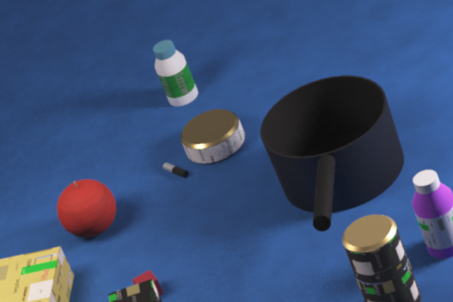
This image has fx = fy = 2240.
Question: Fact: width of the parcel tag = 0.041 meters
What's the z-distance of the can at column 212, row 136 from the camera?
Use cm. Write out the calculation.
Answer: True size ≈ 8.3 cm
Edges: (184, 148), (240, 125)
Size in pixels = √((240 - 184)² + (148 - 125)²) = 61 px
Distance from the camera = focal length × true size / size in pixels = 2240 × 8.3 / 61 = 304.8 cm
